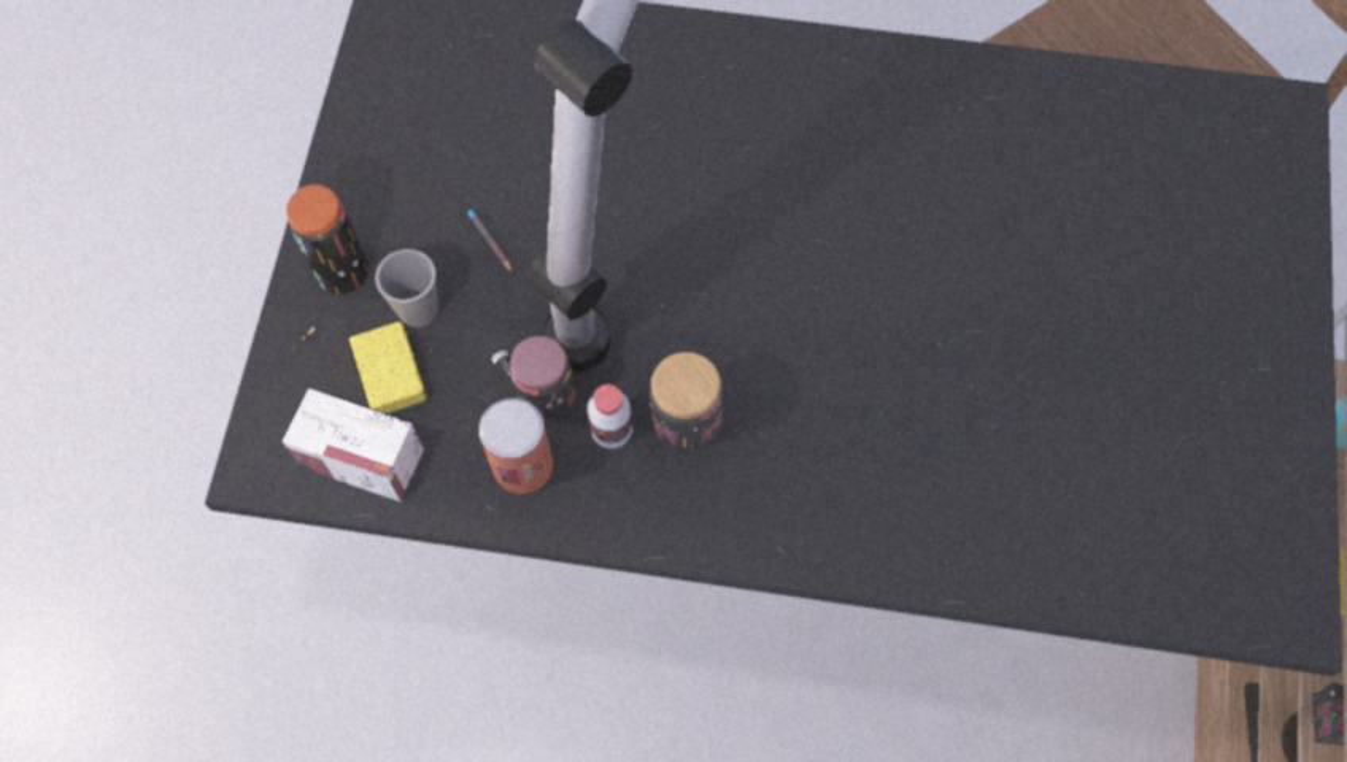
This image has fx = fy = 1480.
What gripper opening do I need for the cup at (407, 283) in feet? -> 0.2 feet
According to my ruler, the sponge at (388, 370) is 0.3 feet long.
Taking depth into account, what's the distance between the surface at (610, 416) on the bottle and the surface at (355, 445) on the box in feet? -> 0.8 feet
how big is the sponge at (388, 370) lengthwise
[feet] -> 0.3 feet
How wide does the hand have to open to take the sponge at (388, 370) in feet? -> 0.2 feet
